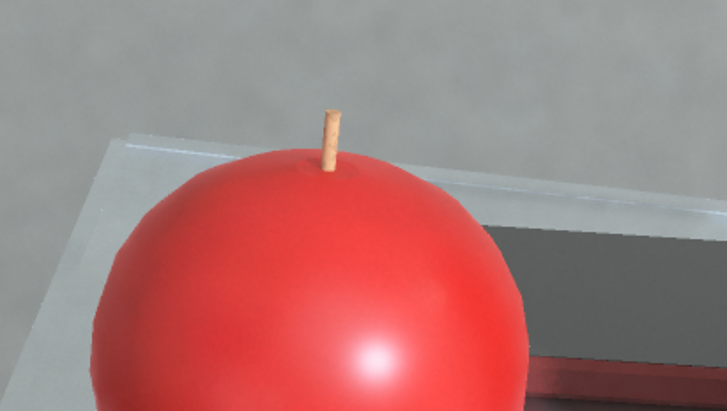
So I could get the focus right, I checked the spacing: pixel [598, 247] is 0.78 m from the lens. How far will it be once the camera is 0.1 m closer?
0.68 m
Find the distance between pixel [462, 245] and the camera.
approximately 0.648 m
